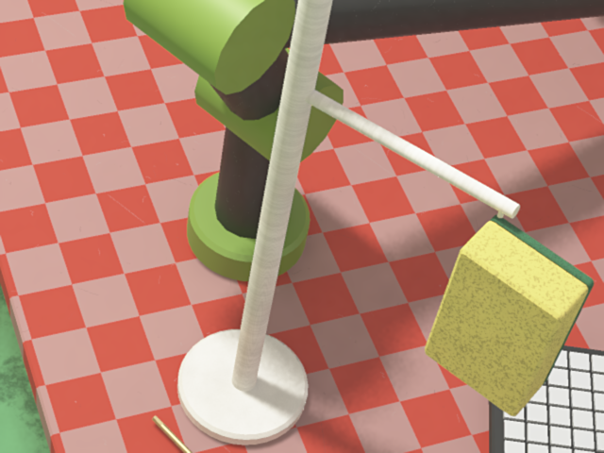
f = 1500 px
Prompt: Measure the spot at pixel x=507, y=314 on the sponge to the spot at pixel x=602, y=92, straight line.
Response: It comes to 657 millimetres.

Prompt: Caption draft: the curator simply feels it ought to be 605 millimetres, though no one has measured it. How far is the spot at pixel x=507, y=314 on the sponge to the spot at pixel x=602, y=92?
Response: I get 657 millimetres.

